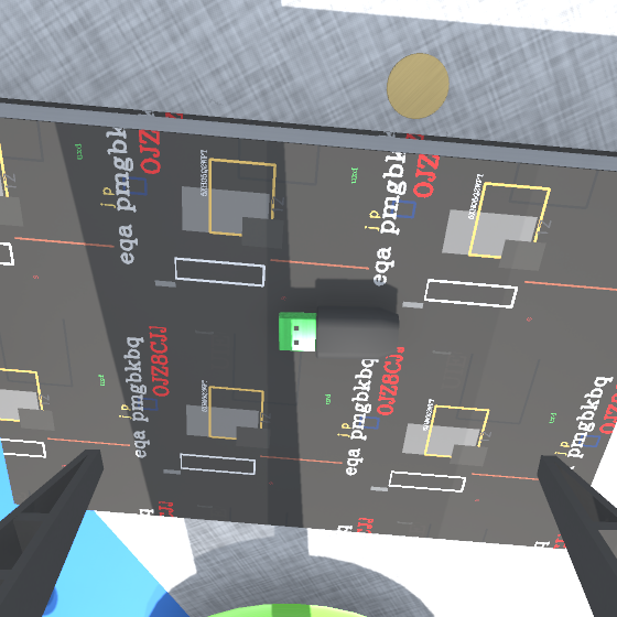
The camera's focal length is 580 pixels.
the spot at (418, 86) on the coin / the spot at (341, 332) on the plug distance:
8.2 cm
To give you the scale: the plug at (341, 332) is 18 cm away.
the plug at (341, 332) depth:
18 cm
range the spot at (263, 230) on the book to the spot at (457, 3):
8.9 cm
